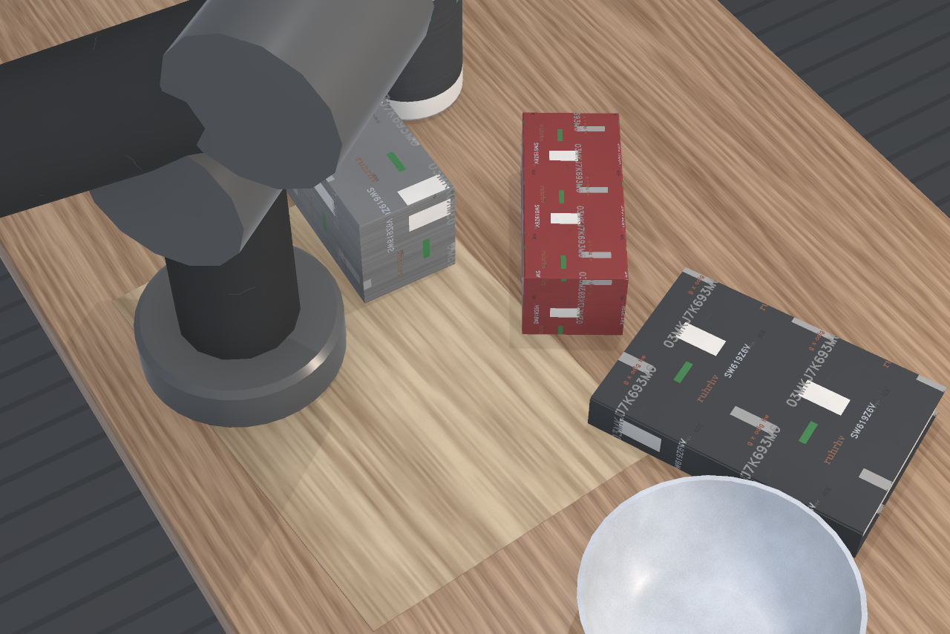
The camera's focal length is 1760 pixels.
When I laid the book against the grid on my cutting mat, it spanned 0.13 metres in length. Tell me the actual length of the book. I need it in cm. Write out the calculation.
Real span ≈ 13.0 cm, as given
Answer: 13.0 cm
